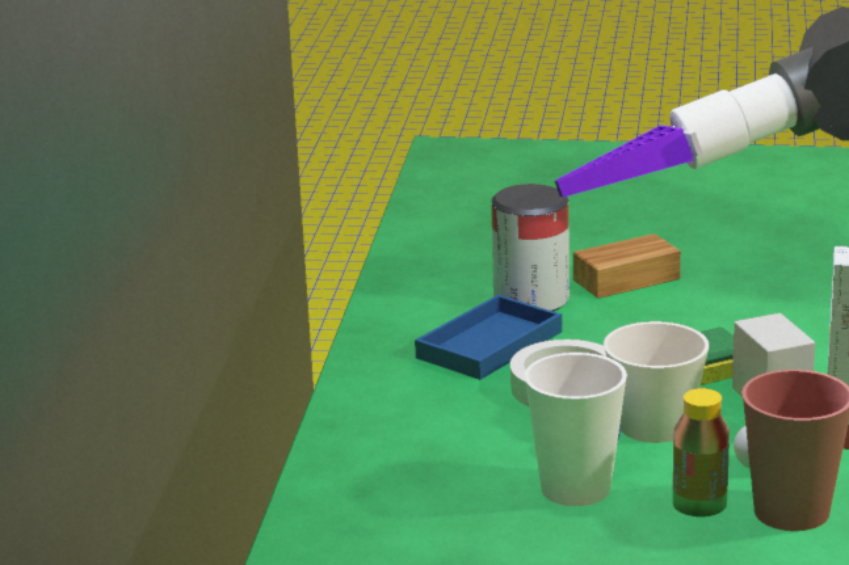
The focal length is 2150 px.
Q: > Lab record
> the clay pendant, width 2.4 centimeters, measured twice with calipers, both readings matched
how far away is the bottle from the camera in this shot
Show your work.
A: True span ≈ 4.4 cm
Endpoints: (673, 452), (728, 453)
Span in pixels = √((728 - 673)² + (453 - 452)²) = 55 px
Distance from the camera = focal length · true span / span in pixels = 2150 · 4.4 / 55 = 172.0 cm
